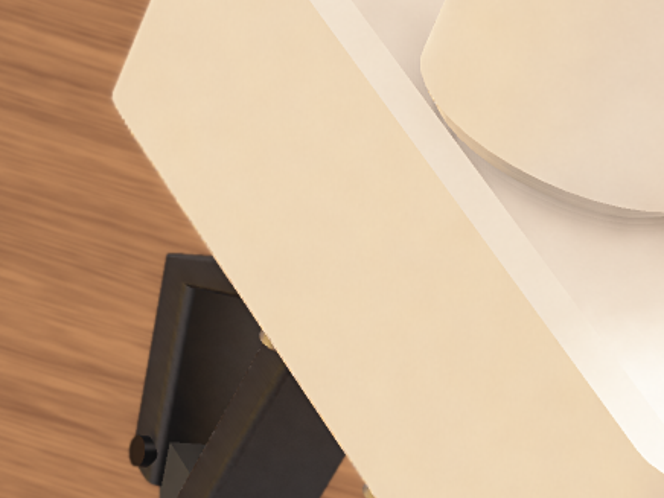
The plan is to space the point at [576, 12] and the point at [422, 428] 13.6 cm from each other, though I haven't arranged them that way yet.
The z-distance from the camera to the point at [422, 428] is 71.9 cm.
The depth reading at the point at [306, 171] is 74.7 cm.
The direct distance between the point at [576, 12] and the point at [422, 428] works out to 5.6 cm.
